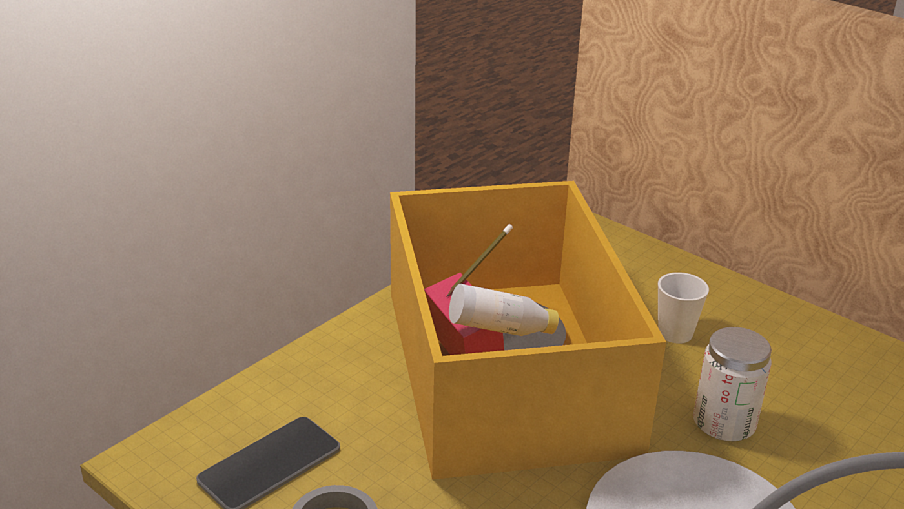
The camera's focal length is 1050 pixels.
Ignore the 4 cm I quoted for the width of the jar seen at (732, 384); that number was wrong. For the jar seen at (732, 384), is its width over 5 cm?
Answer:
Yes.
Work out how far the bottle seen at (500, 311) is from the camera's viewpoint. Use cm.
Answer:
126 cm.
